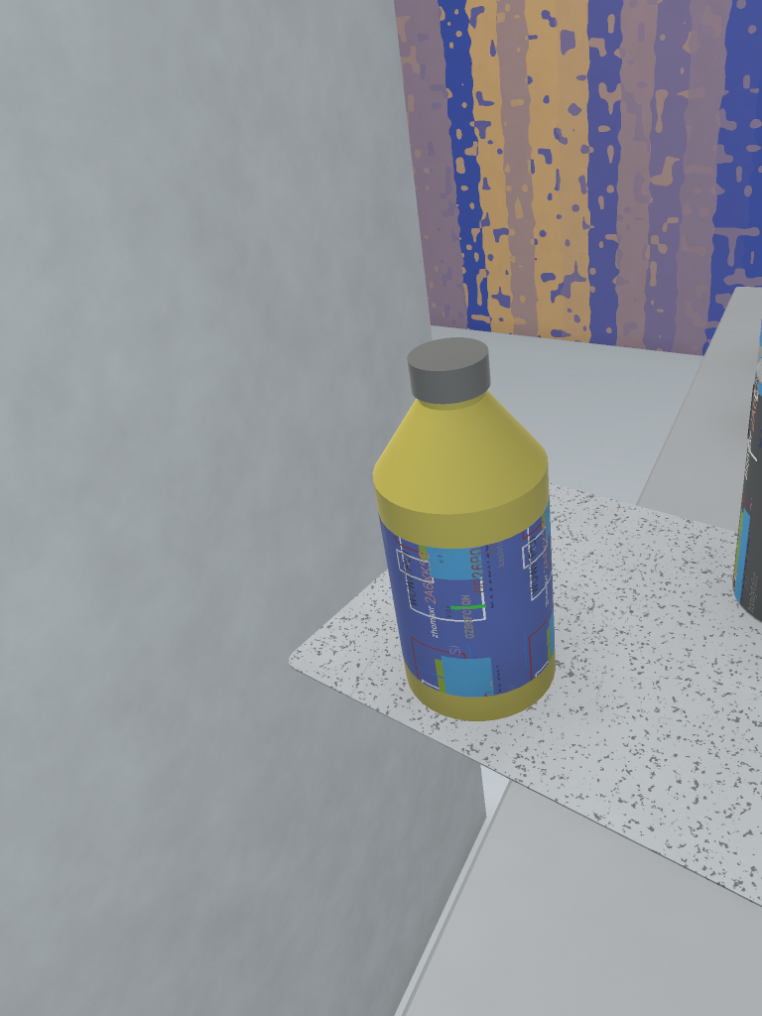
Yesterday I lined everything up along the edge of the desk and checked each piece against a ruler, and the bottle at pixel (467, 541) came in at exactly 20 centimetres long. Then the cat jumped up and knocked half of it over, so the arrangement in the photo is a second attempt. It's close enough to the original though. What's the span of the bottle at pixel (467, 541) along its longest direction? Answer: 20 centimetres
